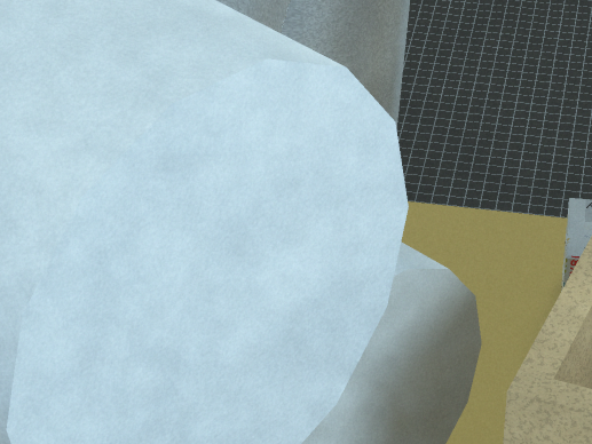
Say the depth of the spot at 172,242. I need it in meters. 0.386
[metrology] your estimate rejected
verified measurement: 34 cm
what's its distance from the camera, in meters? 0.34
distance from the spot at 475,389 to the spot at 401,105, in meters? 1.525
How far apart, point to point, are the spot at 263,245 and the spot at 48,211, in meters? 0.045
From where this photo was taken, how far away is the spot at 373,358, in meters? 0.601
